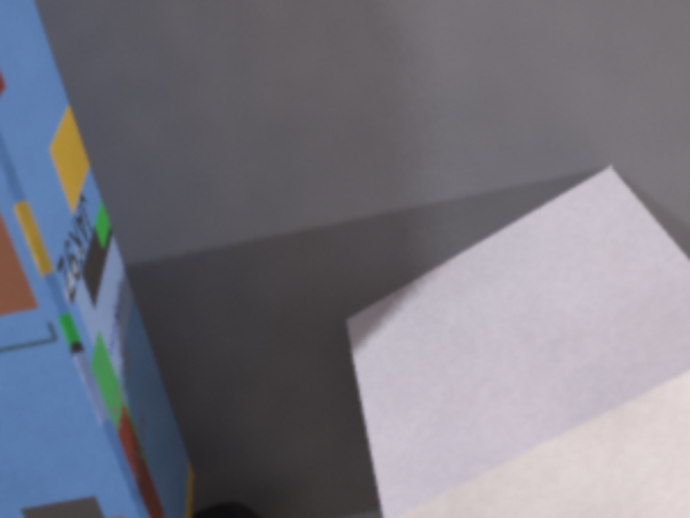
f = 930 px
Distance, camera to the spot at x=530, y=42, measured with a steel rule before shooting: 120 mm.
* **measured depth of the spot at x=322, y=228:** 129 mm.
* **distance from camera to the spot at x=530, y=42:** 120 mm.
